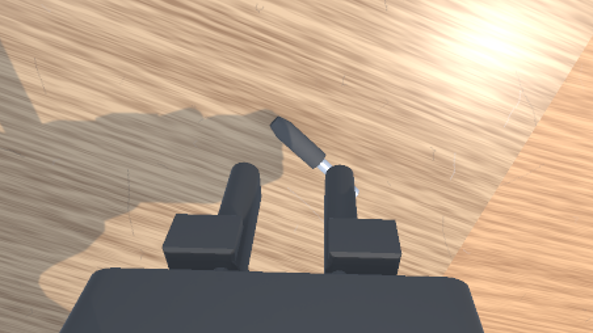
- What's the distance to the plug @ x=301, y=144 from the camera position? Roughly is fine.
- 0.21 meters
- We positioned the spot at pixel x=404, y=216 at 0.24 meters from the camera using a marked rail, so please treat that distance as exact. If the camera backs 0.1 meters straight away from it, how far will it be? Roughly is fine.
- 0.34 meters
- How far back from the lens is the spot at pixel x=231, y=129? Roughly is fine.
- 0.22 meters
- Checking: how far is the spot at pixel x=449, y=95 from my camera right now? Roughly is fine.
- 0.21 meters
